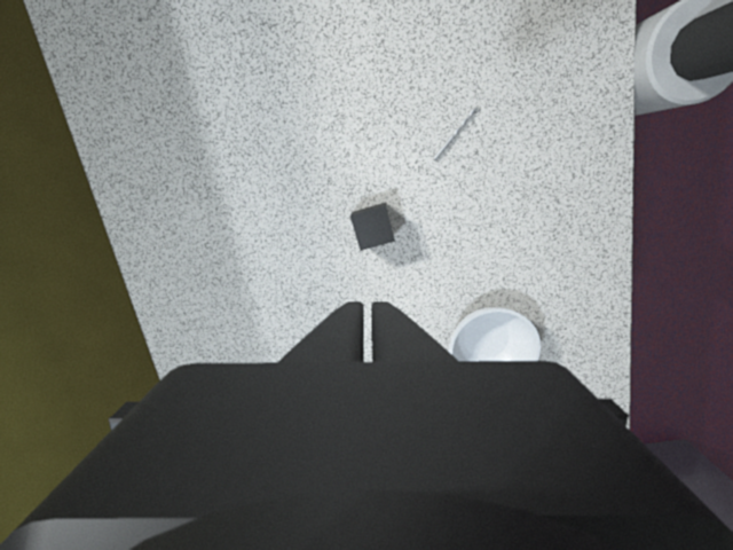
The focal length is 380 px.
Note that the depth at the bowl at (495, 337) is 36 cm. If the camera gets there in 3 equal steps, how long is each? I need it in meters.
That would be 0.12 meters.

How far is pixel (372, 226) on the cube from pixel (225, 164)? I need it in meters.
I get 0.139 meters.

